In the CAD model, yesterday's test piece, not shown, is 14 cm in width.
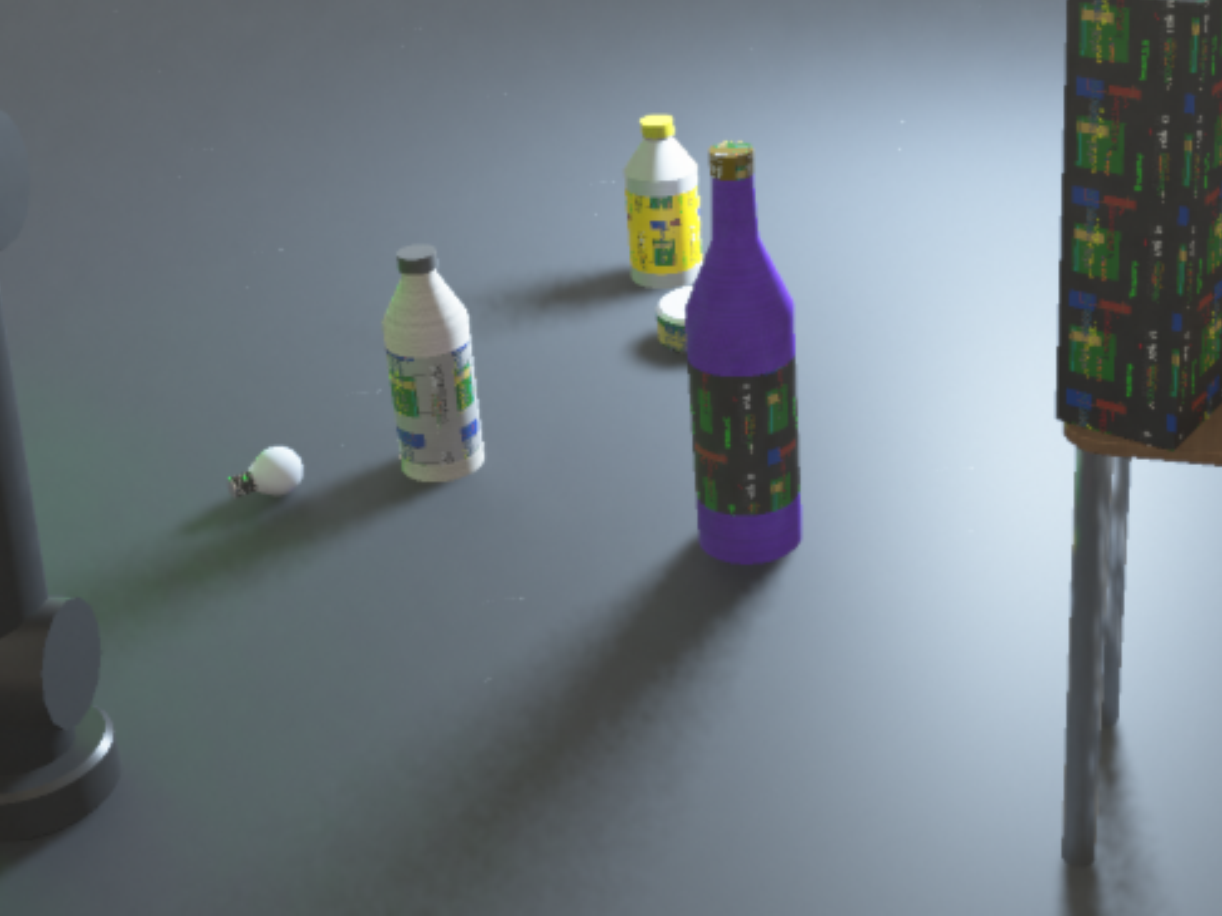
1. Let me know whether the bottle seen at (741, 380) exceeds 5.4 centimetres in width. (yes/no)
Yes
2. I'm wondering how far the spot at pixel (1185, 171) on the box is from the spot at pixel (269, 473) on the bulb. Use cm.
83.6 centimetres
